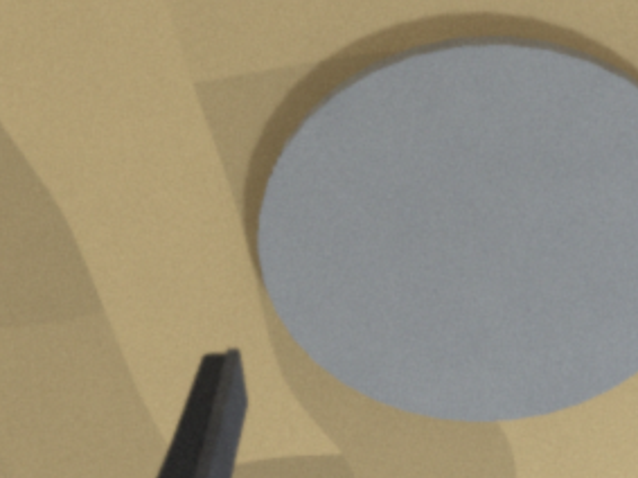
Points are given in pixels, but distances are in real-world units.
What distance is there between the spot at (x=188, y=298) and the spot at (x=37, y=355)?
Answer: 3.7 cm
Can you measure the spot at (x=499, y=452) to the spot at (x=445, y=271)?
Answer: 5.6 cm
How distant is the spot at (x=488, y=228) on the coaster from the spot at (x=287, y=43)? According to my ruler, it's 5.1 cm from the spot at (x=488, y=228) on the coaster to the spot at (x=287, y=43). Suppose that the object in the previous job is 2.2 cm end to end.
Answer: 5.1 cm
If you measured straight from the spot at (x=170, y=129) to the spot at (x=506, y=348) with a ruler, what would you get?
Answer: 8 cm
